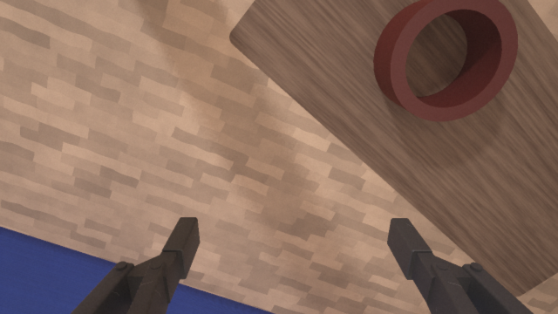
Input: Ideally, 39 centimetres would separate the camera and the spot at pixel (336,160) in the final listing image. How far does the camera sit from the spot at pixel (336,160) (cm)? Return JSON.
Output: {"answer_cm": 32.9}
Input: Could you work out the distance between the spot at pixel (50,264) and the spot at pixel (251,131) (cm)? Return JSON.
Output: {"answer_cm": 43.9}
